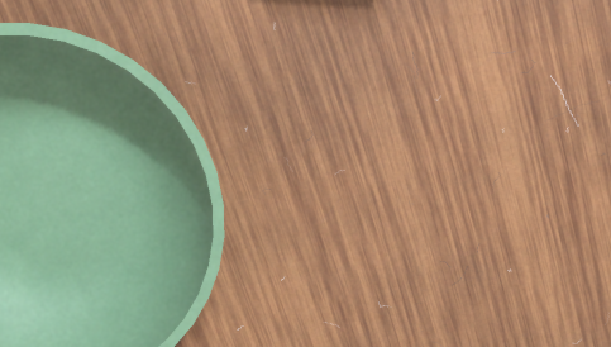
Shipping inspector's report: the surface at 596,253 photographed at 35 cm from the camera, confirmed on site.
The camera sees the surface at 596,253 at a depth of 35 cm.
